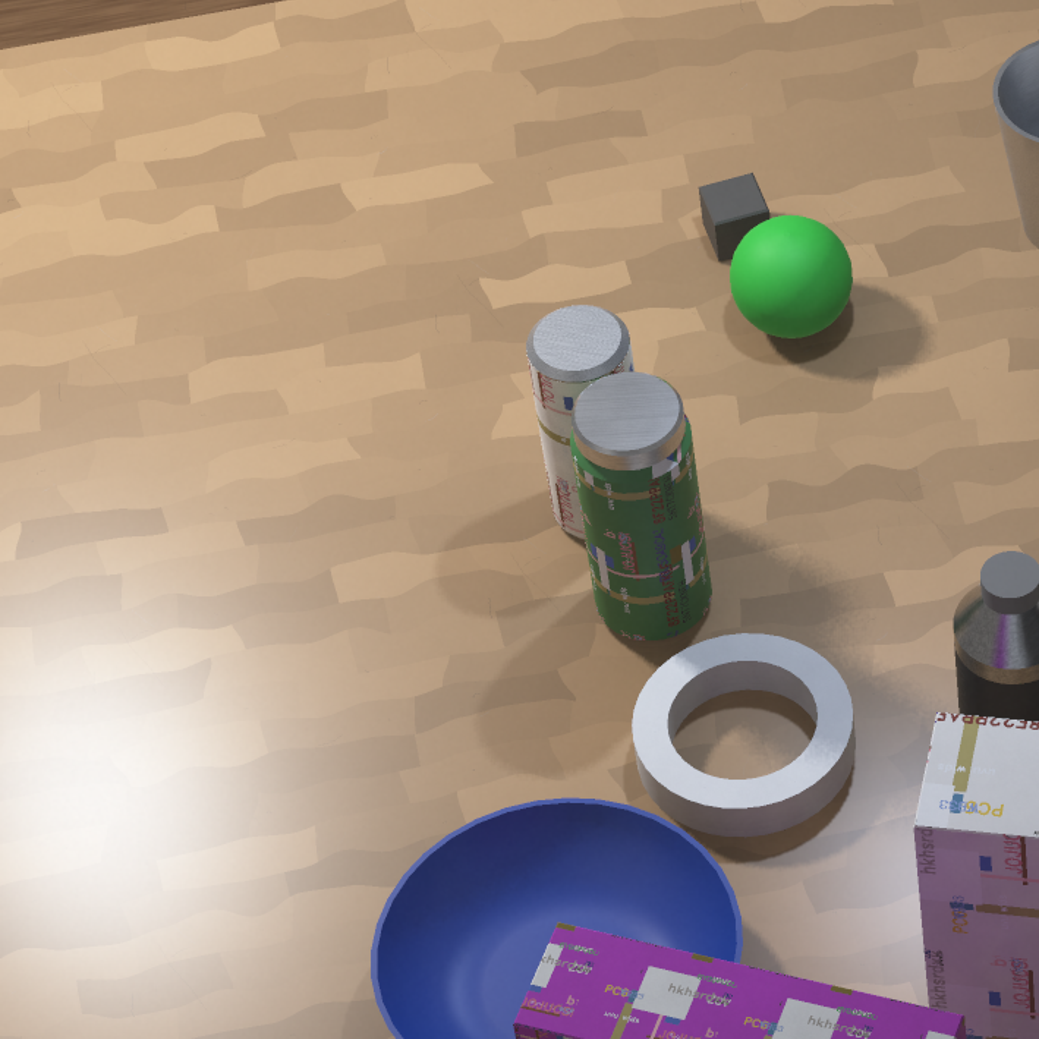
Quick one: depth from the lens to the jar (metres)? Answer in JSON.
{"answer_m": 2.47}
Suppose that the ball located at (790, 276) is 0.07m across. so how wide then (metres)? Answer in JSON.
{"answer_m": 0.07}
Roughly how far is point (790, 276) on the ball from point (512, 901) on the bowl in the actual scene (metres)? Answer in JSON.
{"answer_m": 0.42}
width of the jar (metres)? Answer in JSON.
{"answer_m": 0.06}
